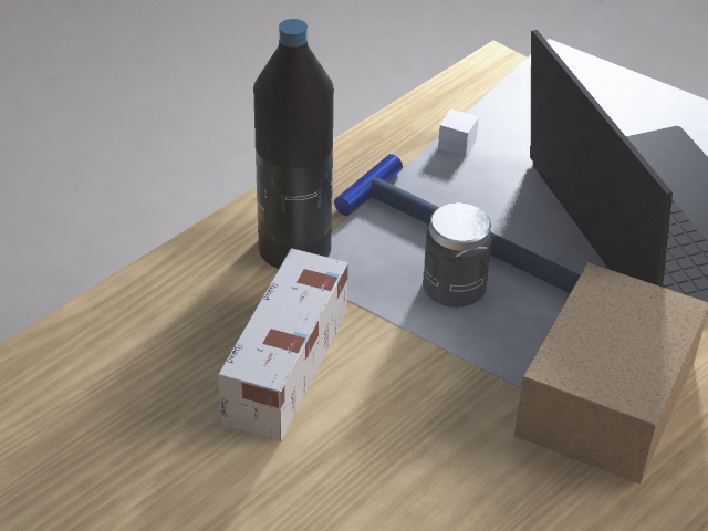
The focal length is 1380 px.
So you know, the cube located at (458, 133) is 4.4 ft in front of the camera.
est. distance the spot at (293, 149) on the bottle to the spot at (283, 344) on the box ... 0.5 ft
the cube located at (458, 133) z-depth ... 4.4 ft
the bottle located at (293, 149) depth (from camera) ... 3.7 ft
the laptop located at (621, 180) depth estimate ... 3.8 ft
